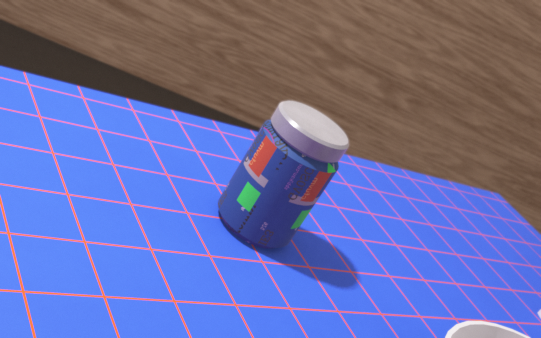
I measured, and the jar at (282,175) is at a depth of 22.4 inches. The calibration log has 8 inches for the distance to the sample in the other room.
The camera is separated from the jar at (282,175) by 22.4 inches.
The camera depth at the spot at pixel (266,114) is 155.5 inches.
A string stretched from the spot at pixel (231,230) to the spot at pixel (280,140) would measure 3.6 inches.
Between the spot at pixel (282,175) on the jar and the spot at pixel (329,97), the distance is 135 inches.
